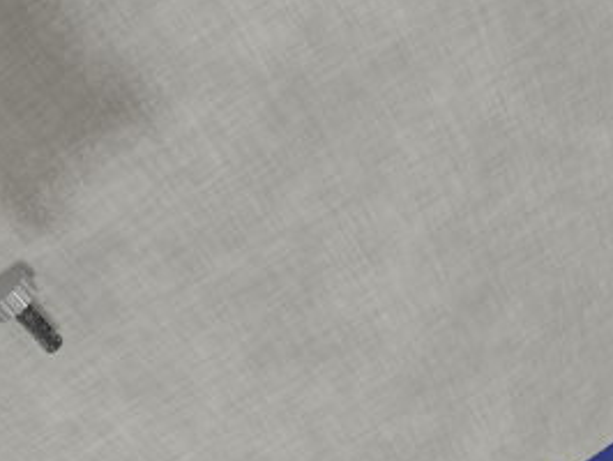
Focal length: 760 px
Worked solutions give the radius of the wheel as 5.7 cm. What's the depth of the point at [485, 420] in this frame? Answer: 36 cm.
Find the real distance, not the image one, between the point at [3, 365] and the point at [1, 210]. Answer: 6 cm.
